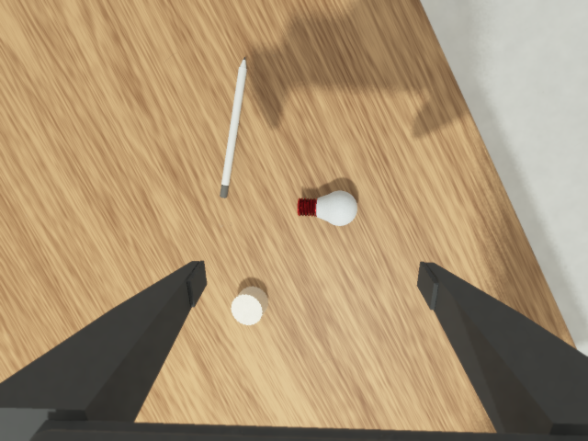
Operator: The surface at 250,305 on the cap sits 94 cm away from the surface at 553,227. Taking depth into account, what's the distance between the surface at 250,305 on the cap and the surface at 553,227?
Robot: 94 cm
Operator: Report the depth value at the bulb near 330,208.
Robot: 22.7 cm
